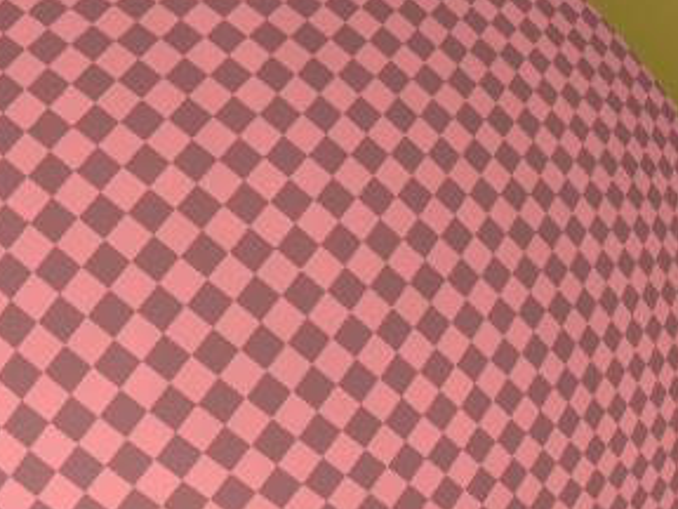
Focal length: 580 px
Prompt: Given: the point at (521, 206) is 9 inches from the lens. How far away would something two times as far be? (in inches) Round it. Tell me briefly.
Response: Going by the figure you gave, it's 18 inches.

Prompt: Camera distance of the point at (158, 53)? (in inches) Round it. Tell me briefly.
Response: The distance from the camera to the point at (158, 53) is 7 inches.

